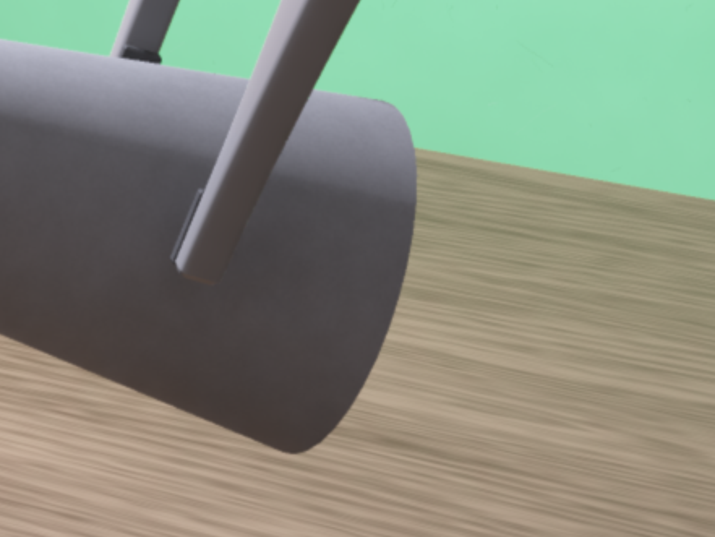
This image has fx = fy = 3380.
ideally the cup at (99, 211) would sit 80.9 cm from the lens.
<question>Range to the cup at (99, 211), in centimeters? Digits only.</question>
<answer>64.4</answer>
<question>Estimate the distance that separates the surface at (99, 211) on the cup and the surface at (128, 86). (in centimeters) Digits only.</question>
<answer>2.8</answer>
